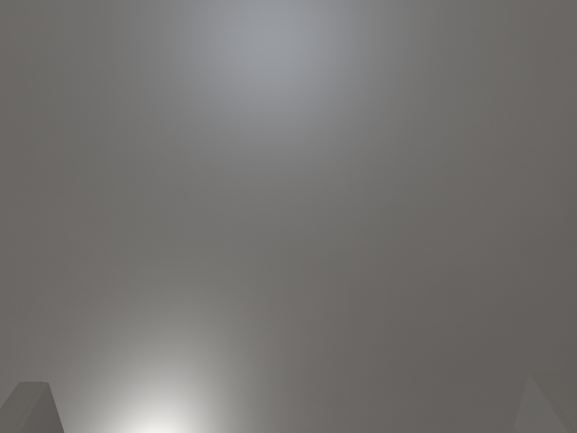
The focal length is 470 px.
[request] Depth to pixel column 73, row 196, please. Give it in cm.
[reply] 15
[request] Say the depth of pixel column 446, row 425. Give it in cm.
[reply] 20
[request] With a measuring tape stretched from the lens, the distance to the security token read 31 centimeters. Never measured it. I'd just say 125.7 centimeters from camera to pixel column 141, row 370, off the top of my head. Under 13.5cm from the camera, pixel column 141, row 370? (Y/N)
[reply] N
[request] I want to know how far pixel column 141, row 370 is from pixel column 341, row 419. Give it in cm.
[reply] 8.4
